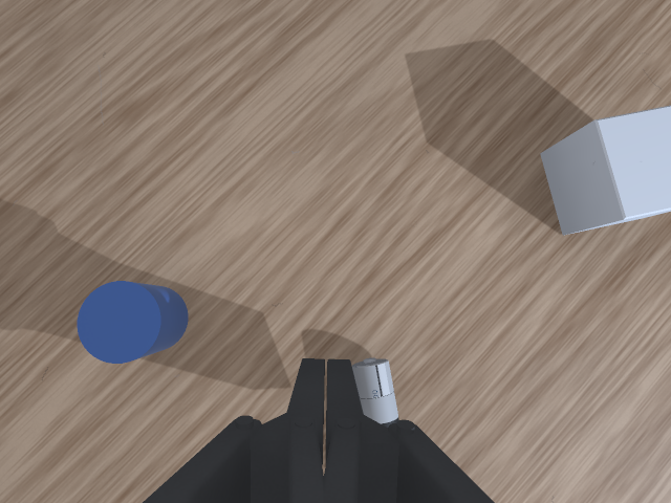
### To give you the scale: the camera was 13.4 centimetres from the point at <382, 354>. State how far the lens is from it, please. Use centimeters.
13.4 centimetres

